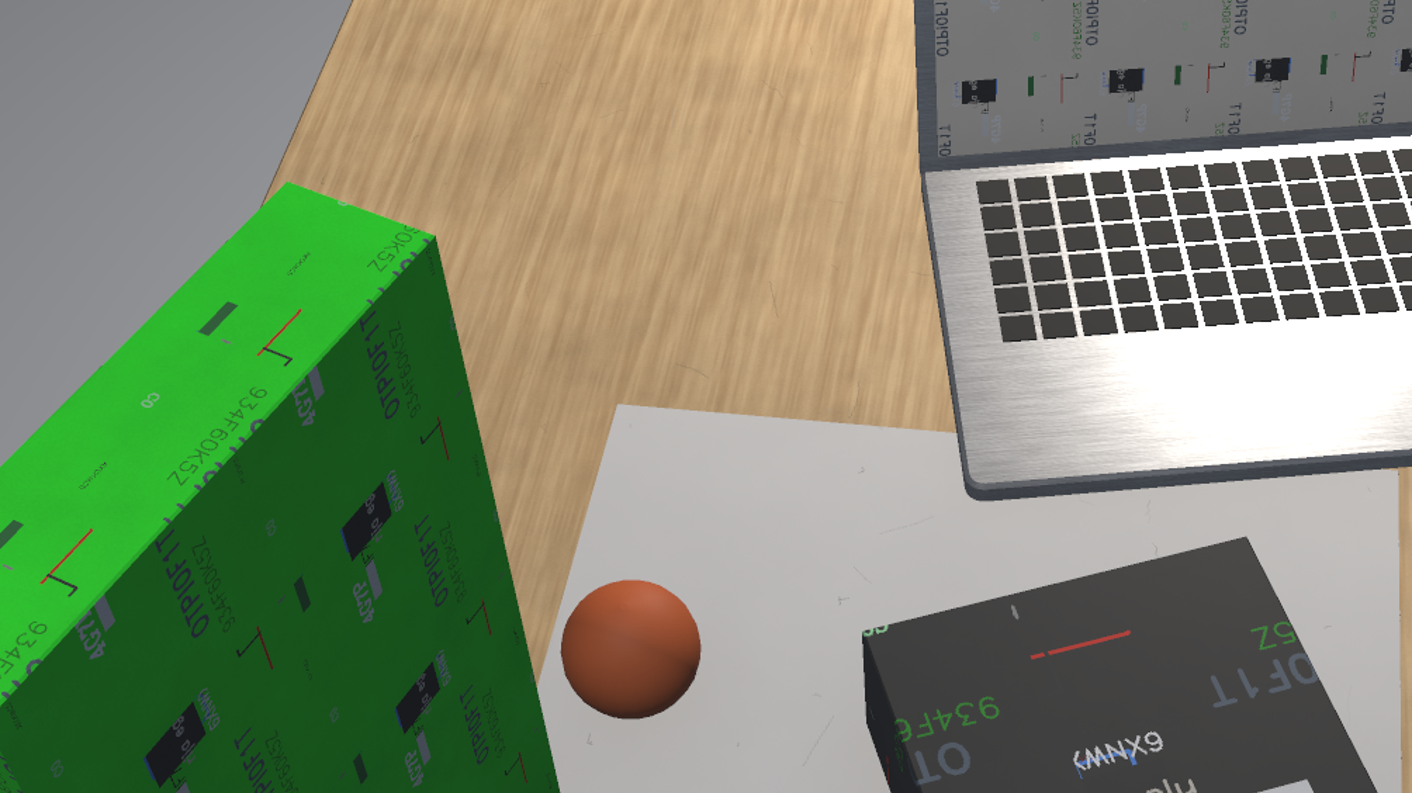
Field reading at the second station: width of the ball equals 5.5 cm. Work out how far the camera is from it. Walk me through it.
Real span = 5.5 cm, as given
Endpoints: (561, 649), (699, 649)
Apparent span = 699 - 561 = 138 px
Focal length ≈ 2380 px
Depth = focal length × real span / apparent span = 2380 × 5.5 / 138 = 94.9 cm
